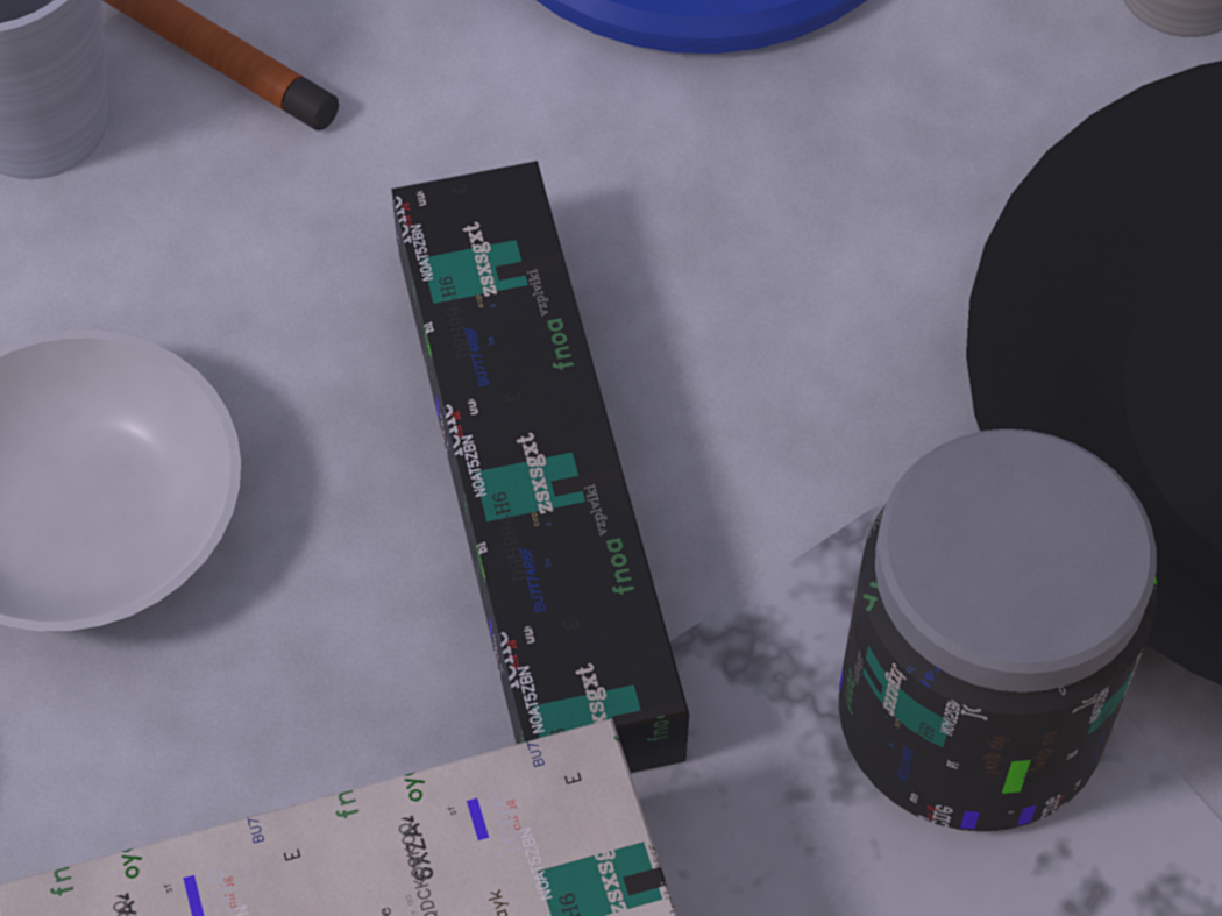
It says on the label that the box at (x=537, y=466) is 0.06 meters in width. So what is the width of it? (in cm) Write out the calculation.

Actual size: about 6.0 cm, as given
So the width is 6.0 cm.
